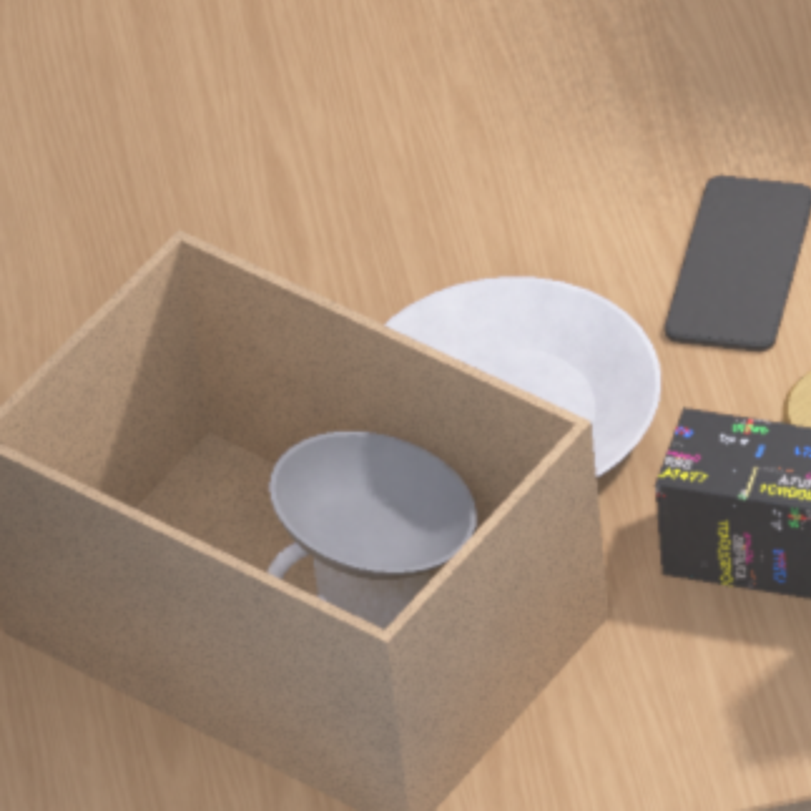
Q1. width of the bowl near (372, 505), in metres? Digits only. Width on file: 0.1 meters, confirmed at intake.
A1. 0.1

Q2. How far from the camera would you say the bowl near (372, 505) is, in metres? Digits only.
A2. 3.46

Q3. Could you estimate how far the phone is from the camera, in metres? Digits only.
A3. 3.69

